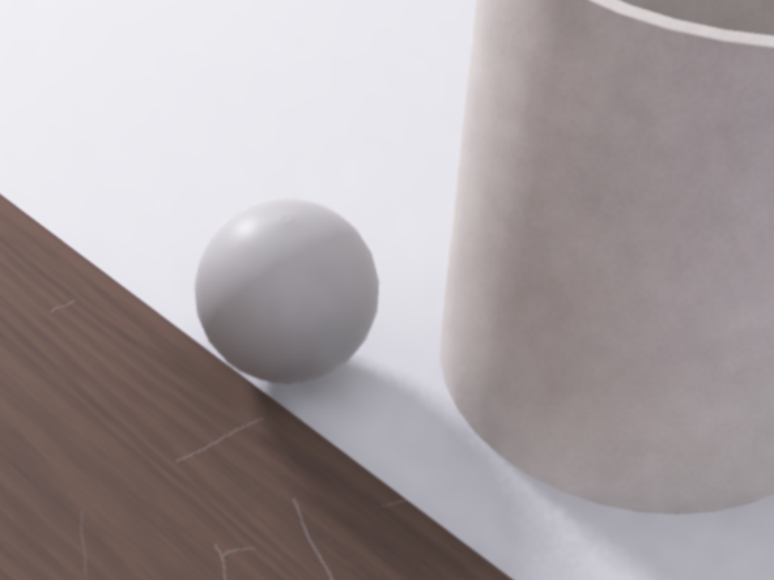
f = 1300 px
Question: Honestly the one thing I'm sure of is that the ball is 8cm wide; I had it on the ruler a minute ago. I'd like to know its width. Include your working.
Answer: Actual size ≈ 8.0 cm, as given
No estimate is needed, so the answer is 8.0 cm.
